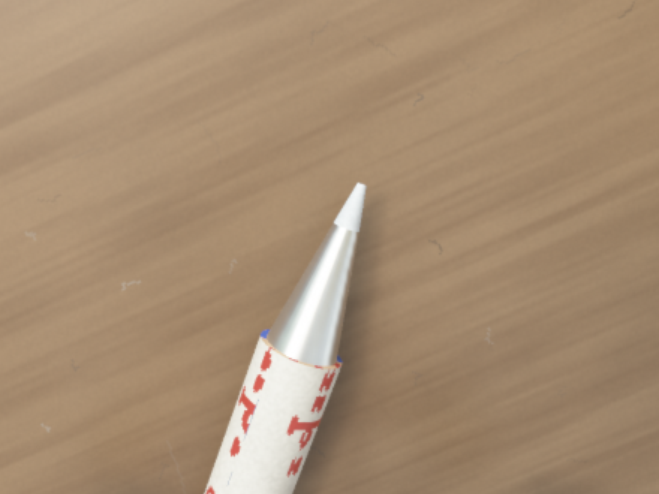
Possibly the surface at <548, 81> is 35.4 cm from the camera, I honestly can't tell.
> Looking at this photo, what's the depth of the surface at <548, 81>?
11 cm
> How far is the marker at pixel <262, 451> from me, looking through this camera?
10.6 cm
